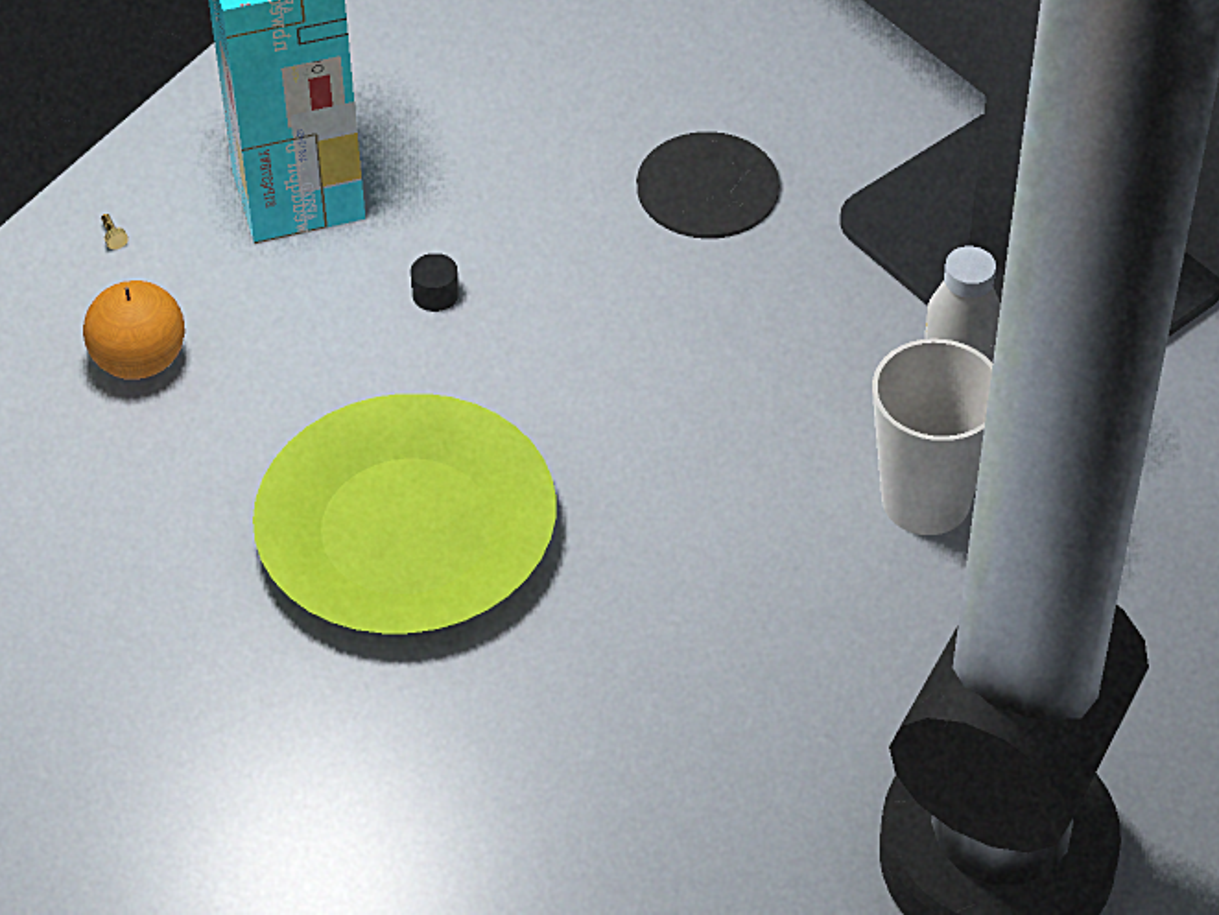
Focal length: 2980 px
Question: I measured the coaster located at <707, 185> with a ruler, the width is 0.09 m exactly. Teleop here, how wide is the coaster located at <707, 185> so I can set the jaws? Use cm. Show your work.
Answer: Real span ≈ 9.0 cm (given)
No estimate is needed, so the answer is 9.0 cm.
